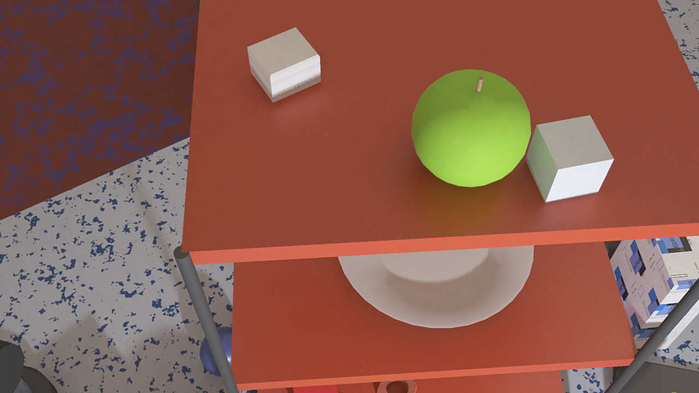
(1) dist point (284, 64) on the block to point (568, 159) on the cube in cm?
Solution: 18.8
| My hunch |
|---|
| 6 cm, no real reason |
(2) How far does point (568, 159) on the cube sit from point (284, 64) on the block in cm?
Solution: 18.8
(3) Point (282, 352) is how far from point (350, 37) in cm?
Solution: 26.9
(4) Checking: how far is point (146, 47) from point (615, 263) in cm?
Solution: 170.8
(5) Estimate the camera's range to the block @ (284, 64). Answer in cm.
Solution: 47.5
